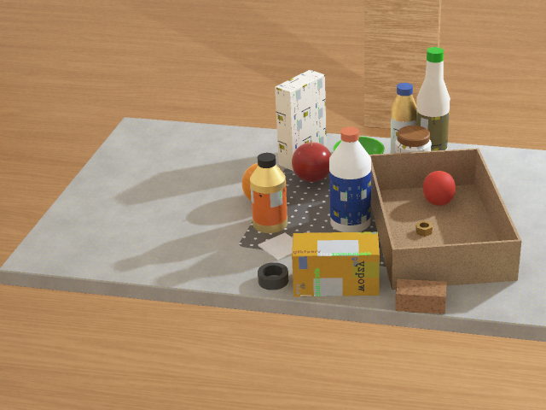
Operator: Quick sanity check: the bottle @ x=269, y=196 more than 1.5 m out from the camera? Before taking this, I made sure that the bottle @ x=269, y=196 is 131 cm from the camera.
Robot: nope
